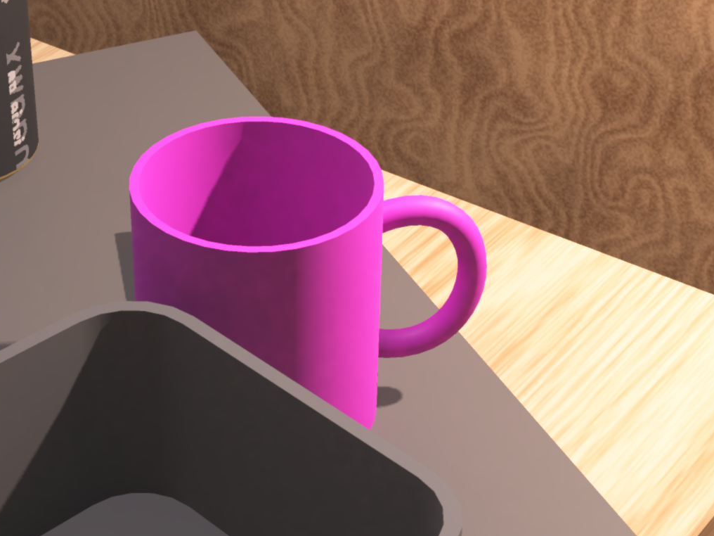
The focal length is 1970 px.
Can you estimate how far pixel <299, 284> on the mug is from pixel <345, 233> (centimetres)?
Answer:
2.1cm.
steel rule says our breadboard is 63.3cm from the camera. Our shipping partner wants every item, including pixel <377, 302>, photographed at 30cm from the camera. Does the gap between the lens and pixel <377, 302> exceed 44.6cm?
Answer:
Yes.
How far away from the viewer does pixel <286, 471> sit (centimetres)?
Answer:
57.8cm.
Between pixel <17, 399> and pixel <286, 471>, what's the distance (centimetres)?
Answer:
8.3cm.
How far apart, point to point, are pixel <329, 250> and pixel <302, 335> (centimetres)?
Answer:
3.1cm.
